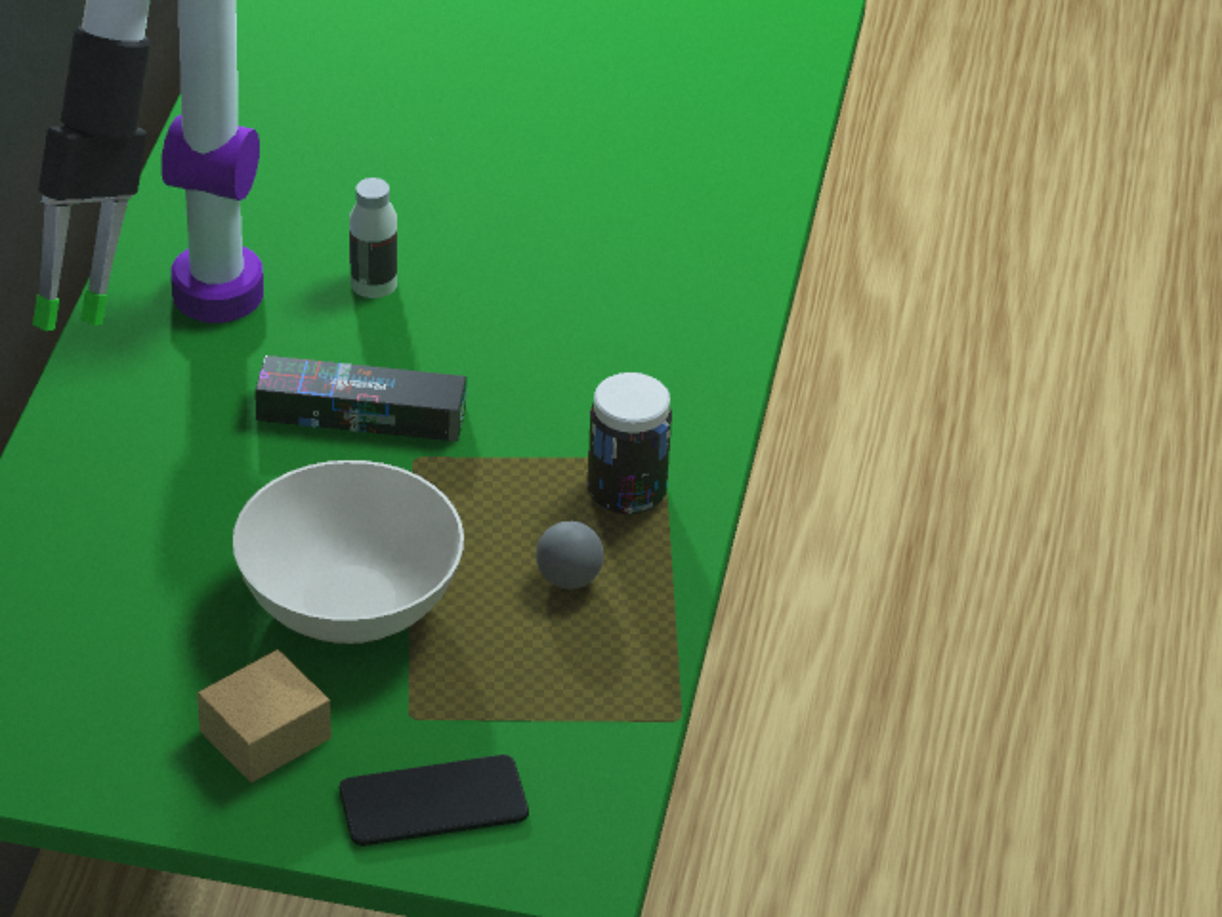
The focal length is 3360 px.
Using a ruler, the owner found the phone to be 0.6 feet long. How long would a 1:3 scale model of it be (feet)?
0.2
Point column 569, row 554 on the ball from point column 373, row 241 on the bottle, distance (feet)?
1.8
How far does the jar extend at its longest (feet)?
0.5
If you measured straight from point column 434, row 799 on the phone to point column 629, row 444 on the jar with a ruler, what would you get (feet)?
1.6
